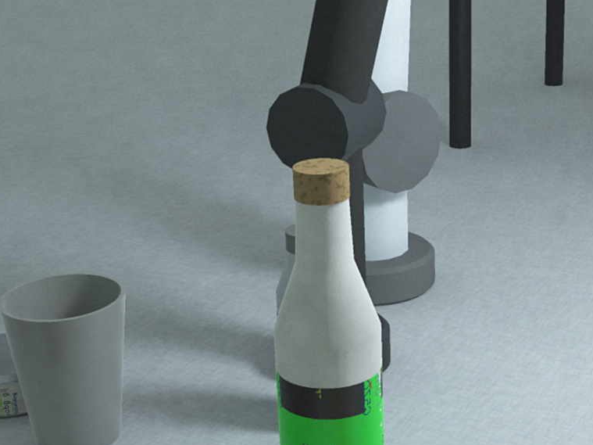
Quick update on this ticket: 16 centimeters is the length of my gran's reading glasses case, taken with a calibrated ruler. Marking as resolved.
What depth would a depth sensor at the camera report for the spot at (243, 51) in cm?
217
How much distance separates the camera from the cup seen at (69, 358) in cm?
76
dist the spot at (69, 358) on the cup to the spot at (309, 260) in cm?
22
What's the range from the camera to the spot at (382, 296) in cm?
100
